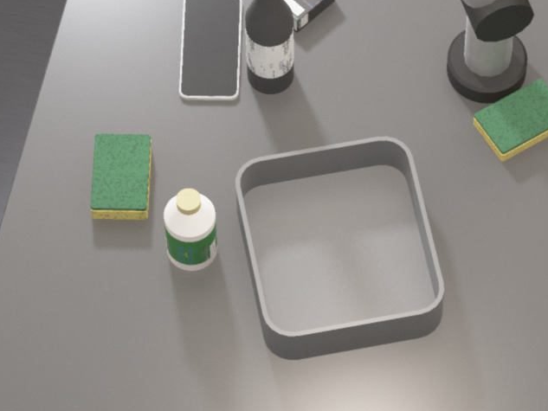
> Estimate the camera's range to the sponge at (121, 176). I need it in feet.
approximately 13.1 ft
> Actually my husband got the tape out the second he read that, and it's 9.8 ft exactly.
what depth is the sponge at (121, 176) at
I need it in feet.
9.8 ft
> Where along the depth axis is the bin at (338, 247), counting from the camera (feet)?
approximately 9.7 ft
